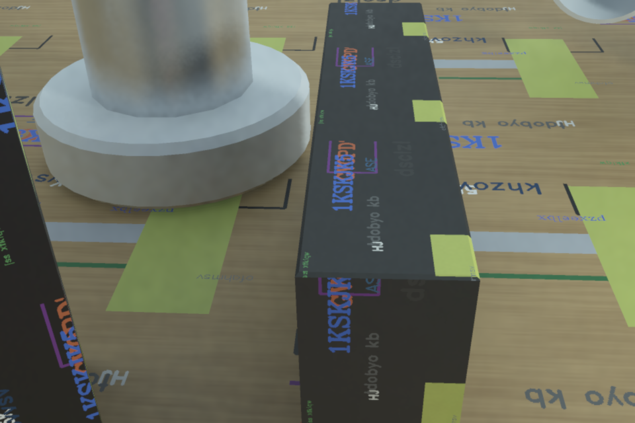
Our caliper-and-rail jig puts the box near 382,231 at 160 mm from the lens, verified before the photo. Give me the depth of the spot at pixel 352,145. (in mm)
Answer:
It's 193 mm away.
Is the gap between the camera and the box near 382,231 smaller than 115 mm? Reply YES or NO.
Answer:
NO.
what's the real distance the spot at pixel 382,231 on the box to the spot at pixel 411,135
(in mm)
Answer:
47 mm
